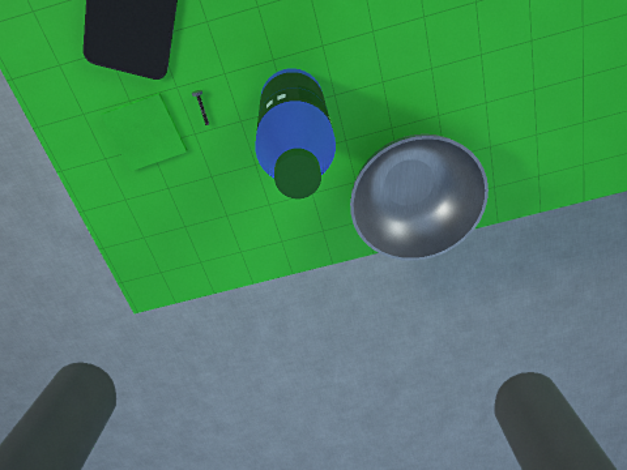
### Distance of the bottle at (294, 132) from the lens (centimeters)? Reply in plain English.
About 35.7 centimetres from the camera.

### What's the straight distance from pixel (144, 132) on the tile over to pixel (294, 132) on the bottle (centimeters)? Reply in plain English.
Roughly 20.2 centimetres.

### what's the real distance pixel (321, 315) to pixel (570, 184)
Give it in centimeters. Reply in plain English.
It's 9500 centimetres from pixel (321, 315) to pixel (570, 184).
I think there's been a mix-up: it looks like 96.3 centimetres, not 9500 centimetres.

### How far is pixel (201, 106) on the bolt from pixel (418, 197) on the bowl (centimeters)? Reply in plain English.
About 23.2 centimetres apart.

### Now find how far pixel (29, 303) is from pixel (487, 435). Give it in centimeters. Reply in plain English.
Estimated: 142.1 centimetres.

